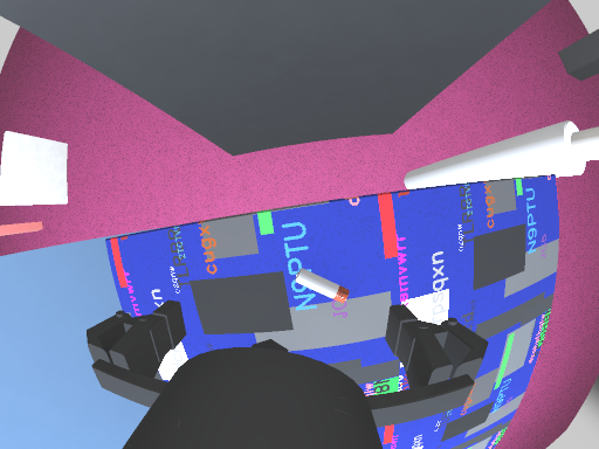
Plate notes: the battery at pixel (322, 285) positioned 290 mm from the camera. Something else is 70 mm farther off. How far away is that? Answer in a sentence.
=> That would be 360 mm.
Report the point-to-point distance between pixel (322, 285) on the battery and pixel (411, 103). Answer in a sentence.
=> Measured point to point, pixel (322, 285) on the battery and pixel (411, 103) are 842 mm apart.
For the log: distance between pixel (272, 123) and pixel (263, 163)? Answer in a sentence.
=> Pixel (272, 123) and pixel (263, 163) are 403 mm apart.
